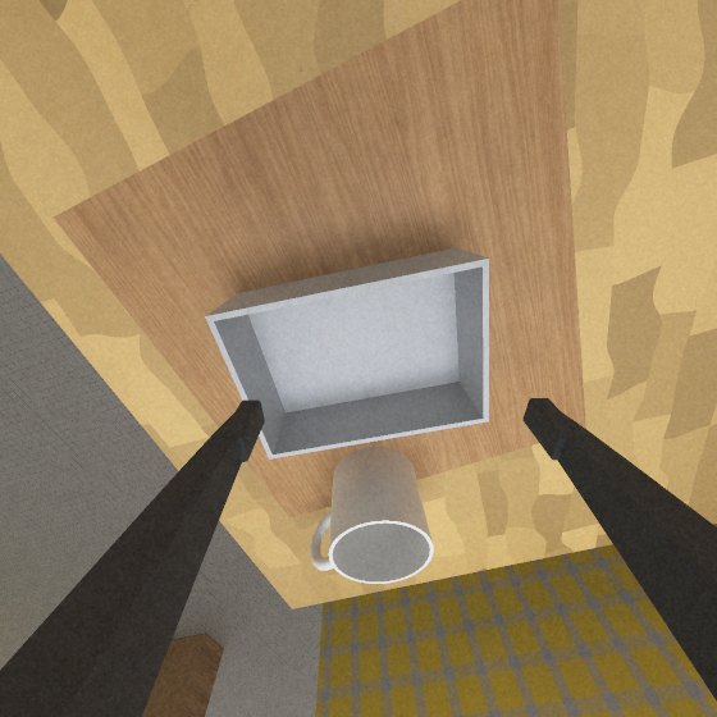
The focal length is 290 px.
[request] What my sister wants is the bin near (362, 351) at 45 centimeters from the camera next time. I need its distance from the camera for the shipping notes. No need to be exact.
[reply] 24 centimeters
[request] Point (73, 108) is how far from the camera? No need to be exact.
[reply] 17 centimeters
